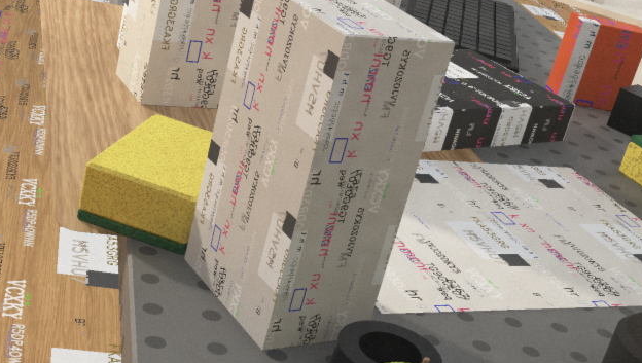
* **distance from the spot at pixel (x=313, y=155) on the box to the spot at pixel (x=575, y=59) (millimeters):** 635
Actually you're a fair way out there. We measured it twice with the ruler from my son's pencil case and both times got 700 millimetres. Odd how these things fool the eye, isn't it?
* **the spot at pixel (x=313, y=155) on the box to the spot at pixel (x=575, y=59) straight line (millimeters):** 700
